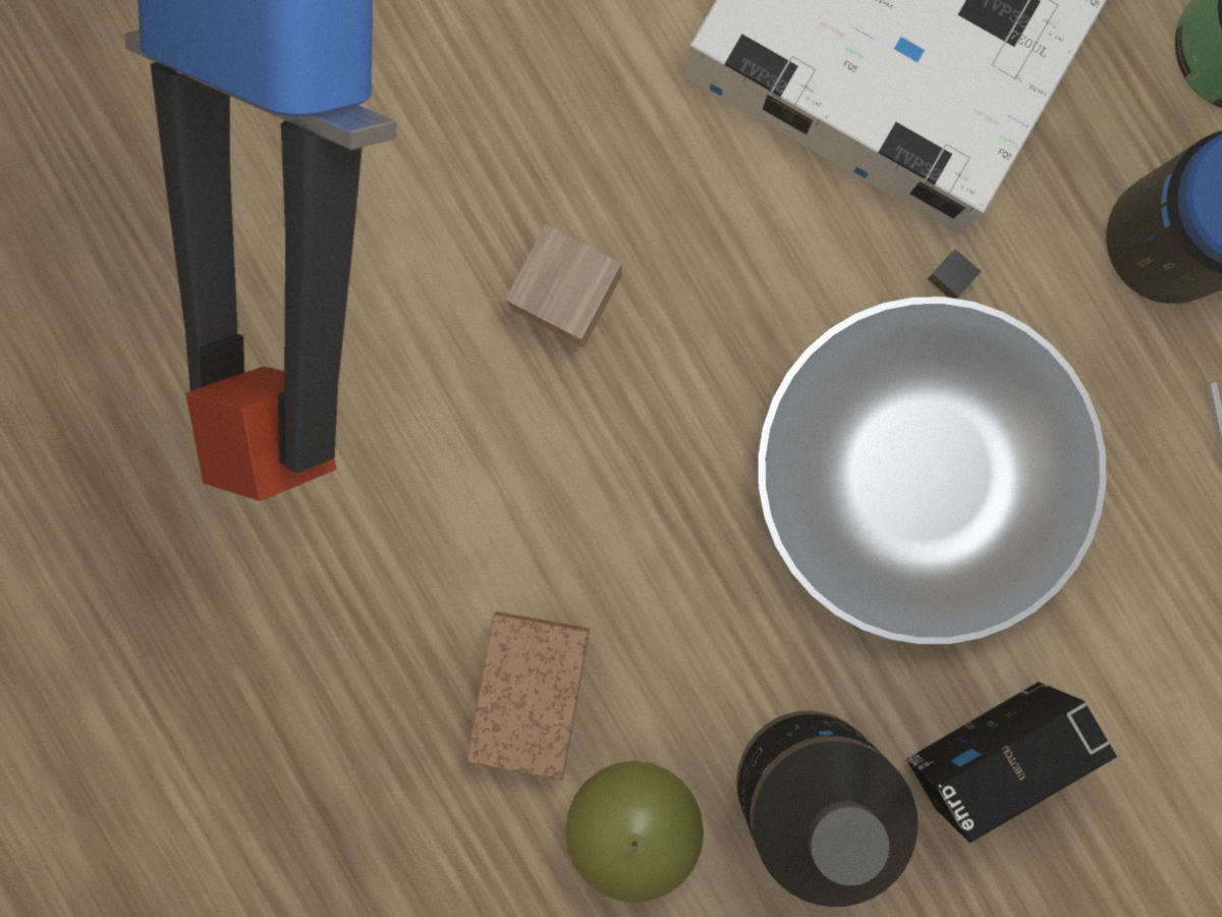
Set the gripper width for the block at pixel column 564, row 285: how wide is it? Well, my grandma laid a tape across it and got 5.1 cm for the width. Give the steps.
Real span ≈ 5.1 cm (as stated)
Answer: 5.1 cm
